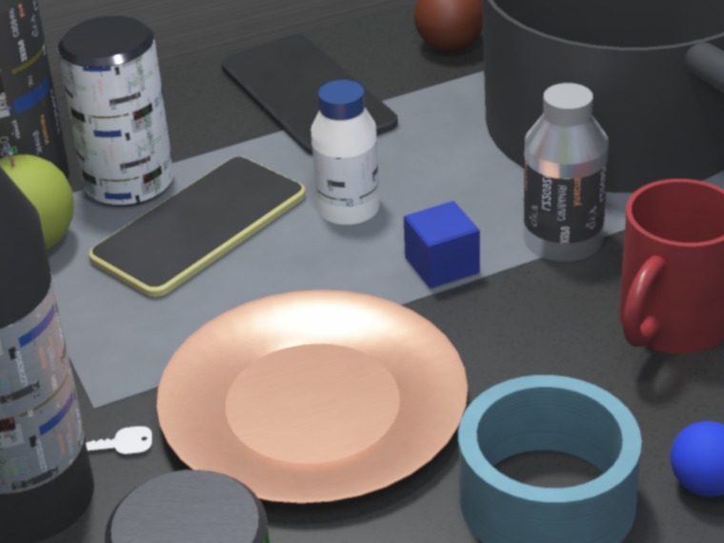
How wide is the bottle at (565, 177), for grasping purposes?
5.1cm
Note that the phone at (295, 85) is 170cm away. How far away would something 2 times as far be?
340cm
